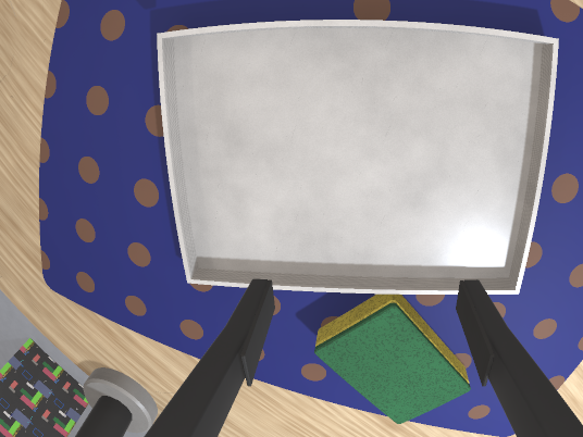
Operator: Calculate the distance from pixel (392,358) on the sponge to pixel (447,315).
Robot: 0.06 meters
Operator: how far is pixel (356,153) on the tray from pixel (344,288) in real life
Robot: 0.09 meters
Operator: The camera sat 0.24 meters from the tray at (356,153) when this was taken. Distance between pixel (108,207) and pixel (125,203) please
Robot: 0.02 meters
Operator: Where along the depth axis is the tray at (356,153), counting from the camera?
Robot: 0.24 meters
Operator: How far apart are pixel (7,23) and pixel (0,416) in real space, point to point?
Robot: 1.45 meters
